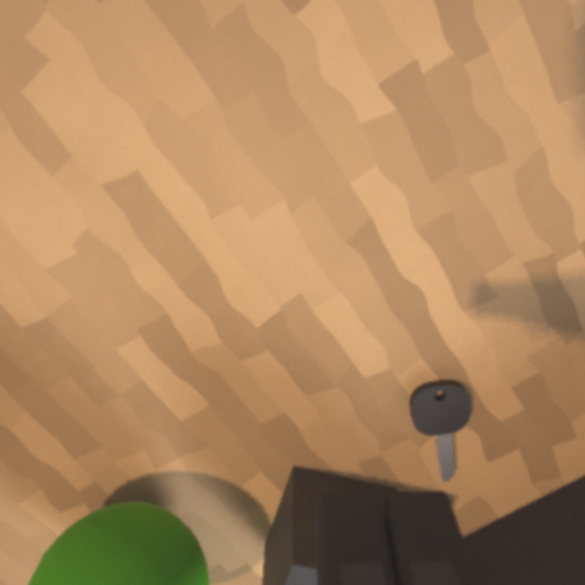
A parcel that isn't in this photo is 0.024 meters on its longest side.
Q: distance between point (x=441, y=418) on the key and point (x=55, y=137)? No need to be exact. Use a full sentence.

A straight line from point (x=441, y=418) on the key to point (x=55, y=137) would be 0.15 meters long.

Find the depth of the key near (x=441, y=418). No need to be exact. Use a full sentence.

The camera sees the key near (x=441, y=418) at a depth of 0.18 meters.

